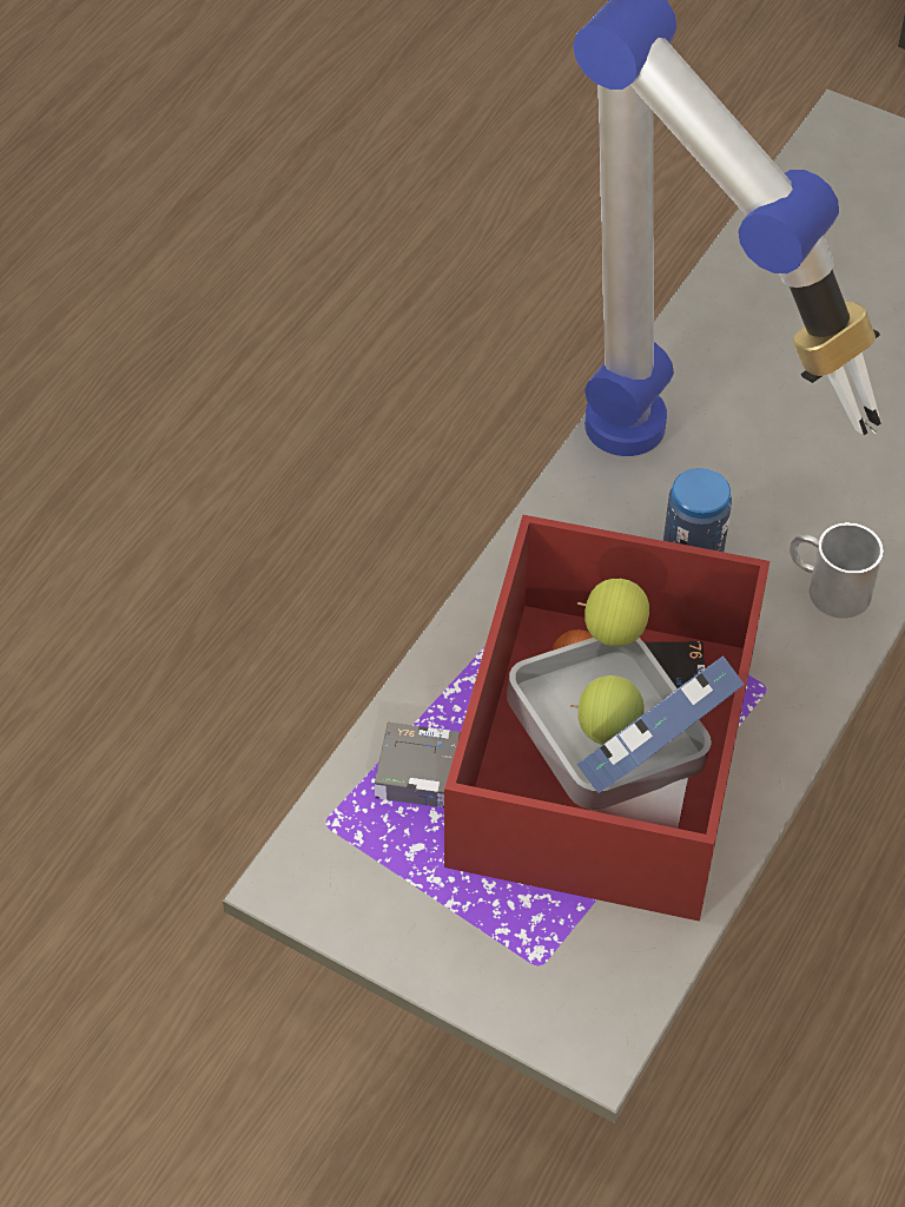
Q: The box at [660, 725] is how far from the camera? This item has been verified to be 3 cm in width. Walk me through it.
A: True size = 3.0 cm (your figure)
Edges: (649, 709), (672, 740)
Apparent size = sqrt((672 - 649)^2 + (740 - 709)^2) = 39 px
Focal length ≈ 2300 px
Distance = focal length * true size / apparent size = 2300 * 3.0 / 39 = 176.9 cm
